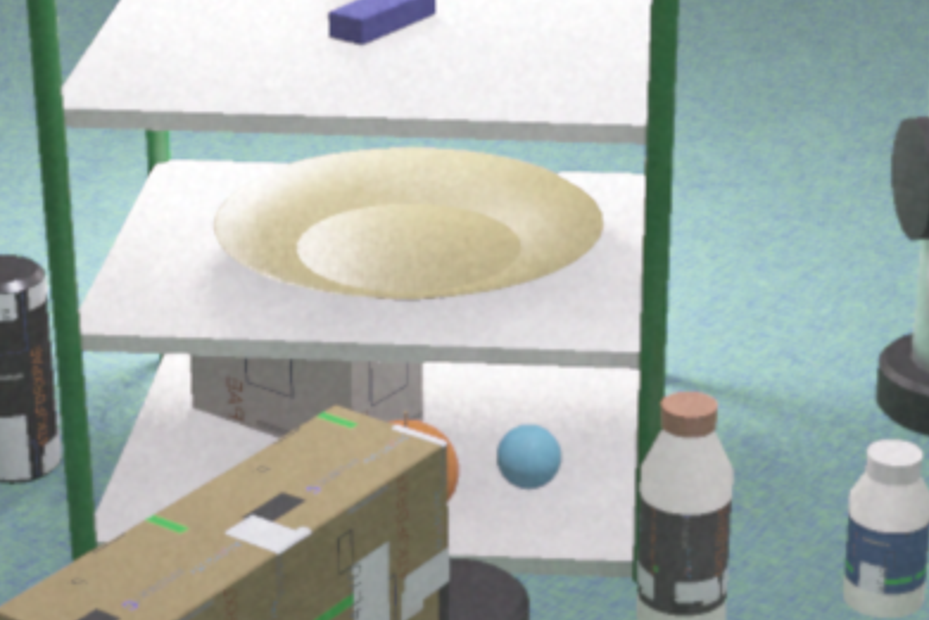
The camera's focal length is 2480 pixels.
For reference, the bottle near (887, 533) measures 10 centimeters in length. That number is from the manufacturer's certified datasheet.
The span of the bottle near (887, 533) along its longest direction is 10 centimeters.
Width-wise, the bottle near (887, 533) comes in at 4 centimeters.
